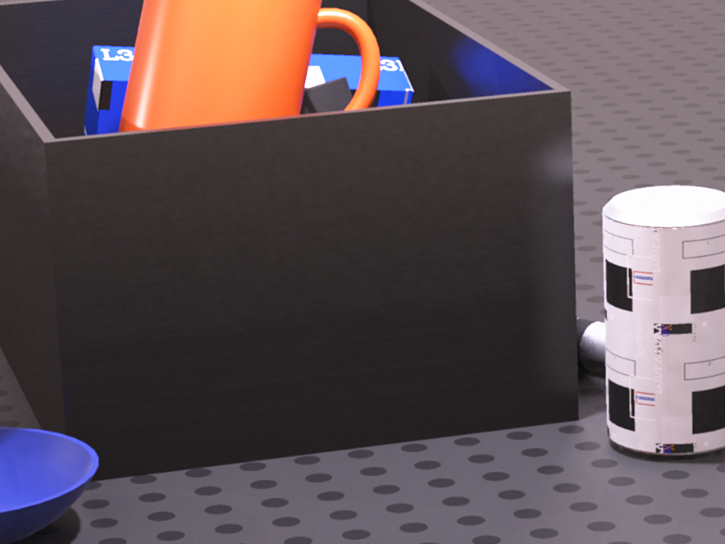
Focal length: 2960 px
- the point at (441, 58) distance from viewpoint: 165 cm
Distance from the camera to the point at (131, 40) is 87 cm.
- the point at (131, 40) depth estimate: 87 cm
